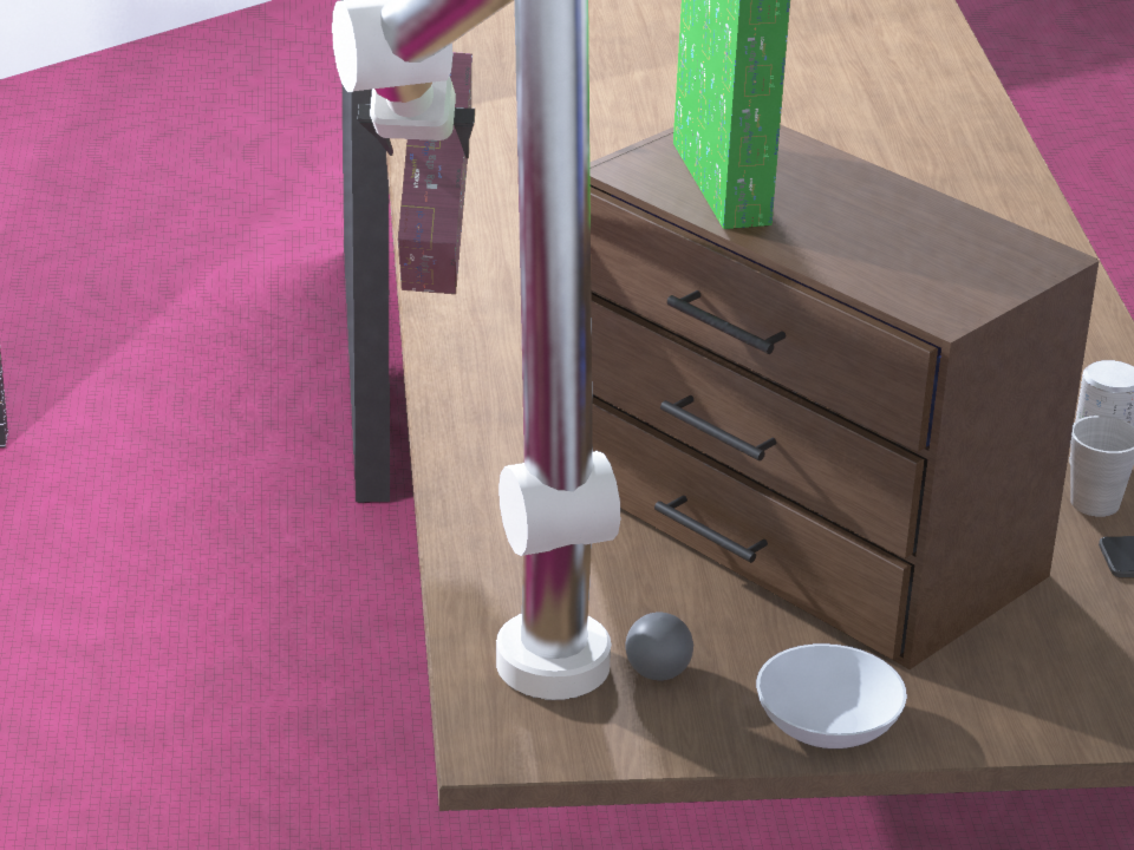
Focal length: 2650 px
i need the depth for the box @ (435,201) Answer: 2.71 m
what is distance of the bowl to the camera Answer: 2.58 m
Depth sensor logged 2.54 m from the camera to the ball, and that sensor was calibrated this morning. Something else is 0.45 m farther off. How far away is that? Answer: 2.99 m
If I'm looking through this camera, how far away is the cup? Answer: 2.81 m
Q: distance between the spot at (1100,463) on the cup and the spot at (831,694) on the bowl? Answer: 0.45 m
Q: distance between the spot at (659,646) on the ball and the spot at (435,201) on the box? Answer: 0.52 m
